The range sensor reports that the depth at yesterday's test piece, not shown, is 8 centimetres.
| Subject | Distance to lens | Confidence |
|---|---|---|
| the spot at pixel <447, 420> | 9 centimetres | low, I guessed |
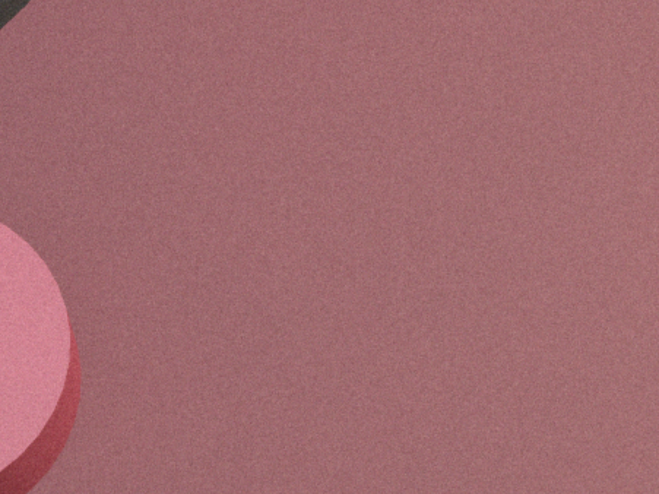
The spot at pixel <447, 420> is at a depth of 71 centimetres.
